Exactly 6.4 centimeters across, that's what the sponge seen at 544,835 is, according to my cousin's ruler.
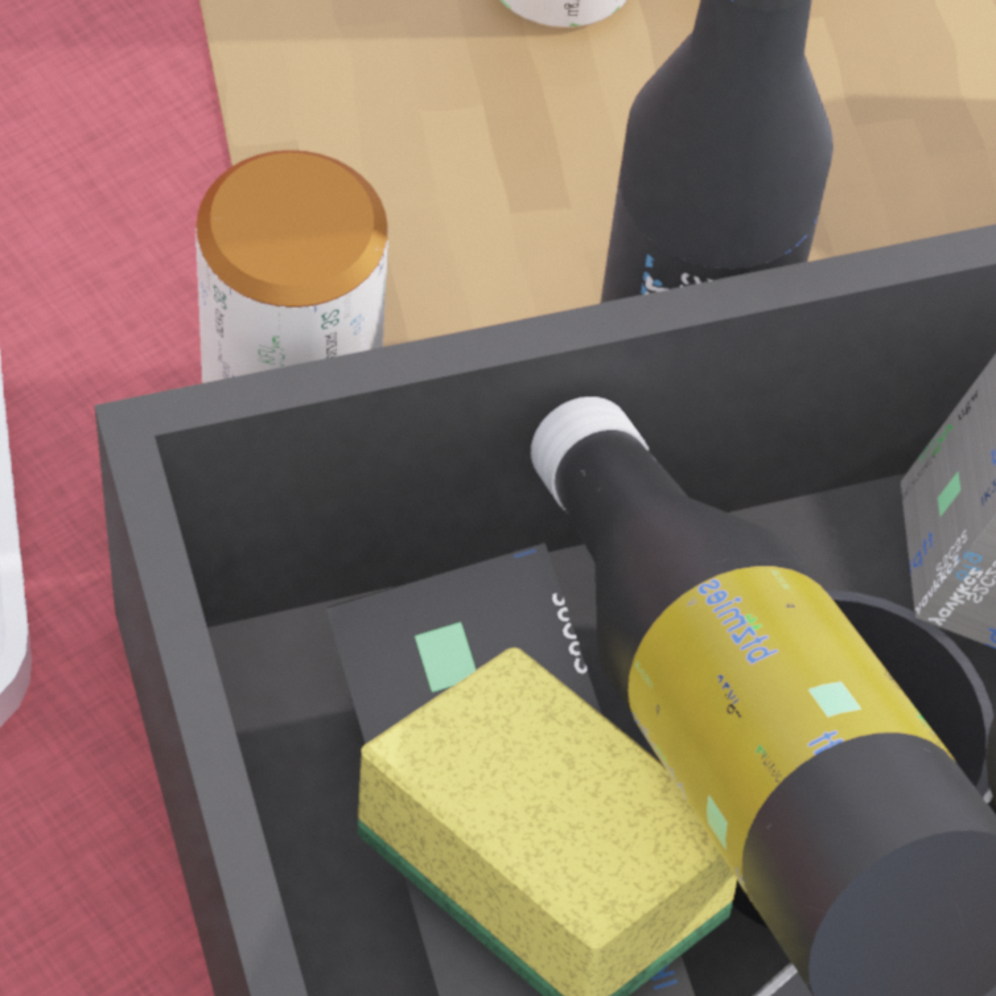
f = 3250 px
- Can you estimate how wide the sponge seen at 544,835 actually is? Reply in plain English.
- The width across the sponge seen at 544,835 works out to 6.4 centimeters.
